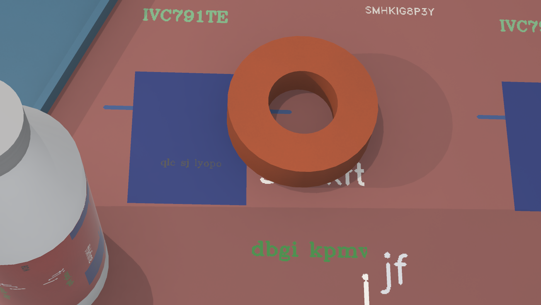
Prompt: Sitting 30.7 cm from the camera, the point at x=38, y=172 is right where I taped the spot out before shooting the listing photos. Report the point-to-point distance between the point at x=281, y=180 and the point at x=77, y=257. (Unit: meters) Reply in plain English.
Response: 0.108 m

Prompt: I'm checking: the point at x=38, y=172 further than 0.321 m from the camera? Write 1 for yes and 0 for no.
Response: 0

